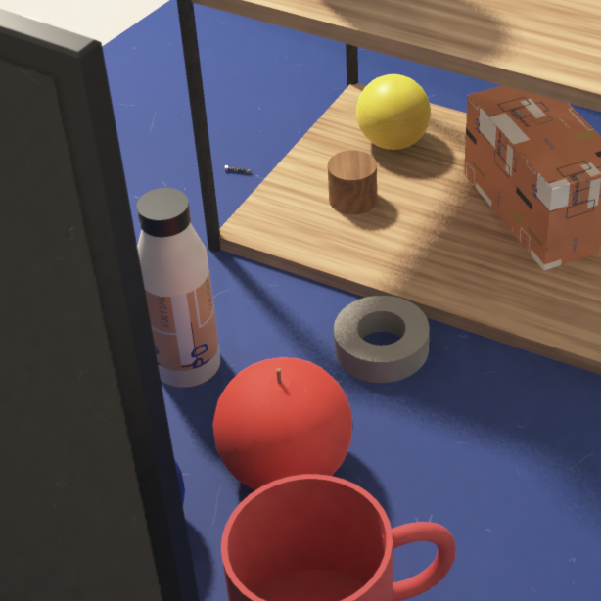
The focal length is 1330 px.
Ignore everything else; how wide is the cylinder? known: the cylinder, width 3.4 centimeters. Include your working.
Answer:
True size ~ 3.4 cm (your figure)
So the width is 3.4 cm.
